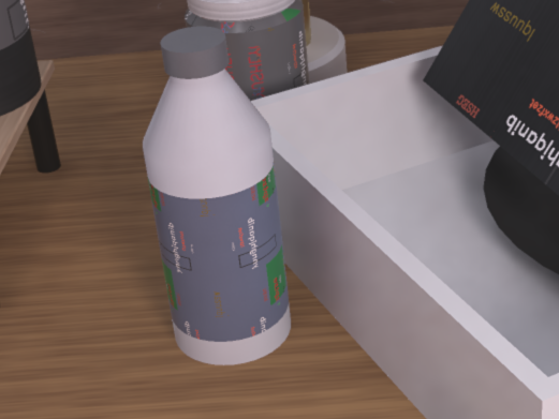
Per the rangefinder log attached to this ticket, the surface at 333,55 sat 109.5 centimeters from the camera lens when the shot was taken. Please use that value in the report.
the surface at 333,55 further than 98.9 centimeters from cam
Yes
